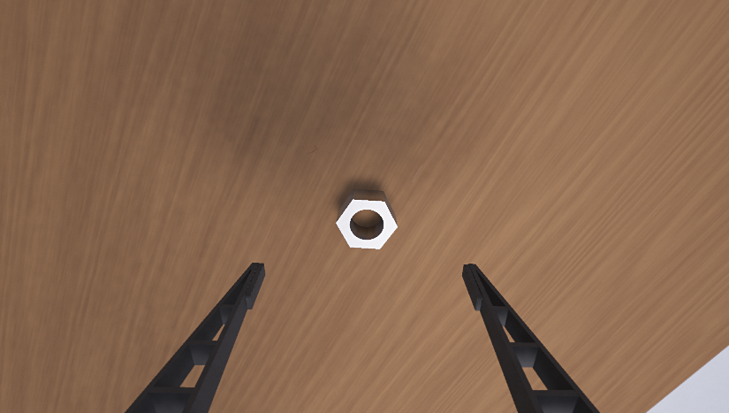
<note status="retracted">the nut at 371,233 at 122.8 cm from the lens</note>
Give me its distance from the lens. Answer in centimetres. 23.2 cm
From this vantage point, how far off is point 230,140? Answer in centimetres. 21.7 cm
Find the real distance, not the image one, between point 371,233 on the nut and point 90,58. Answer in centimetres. 18.5 cm
